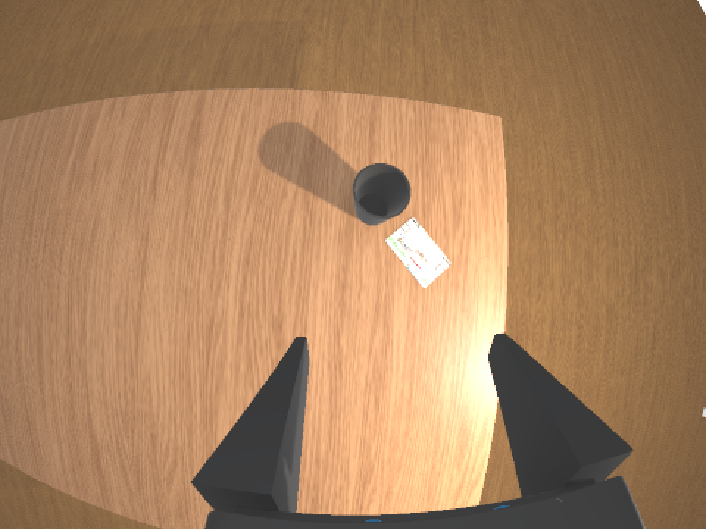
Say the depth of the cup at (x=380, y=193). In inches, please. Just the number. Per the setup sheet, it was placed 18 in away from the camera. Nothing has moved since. 18
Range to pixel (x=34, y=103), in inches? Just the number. 46.2
